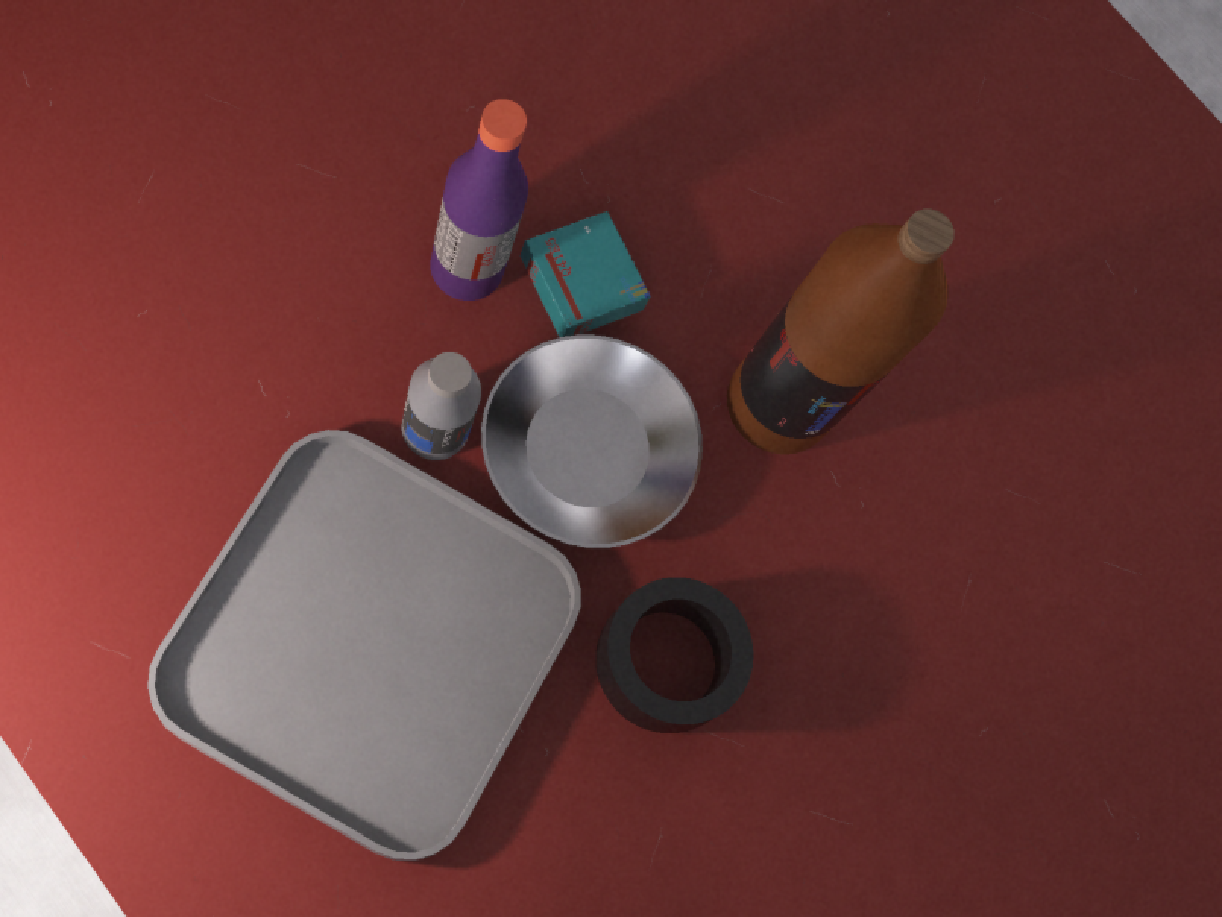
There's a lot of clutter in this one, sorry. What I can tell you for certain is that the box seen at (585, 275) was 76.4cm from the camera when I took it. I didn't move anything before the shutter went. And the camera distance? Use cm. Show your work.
Distance = 76.4 cm (given)
Answer: 76.4 cm
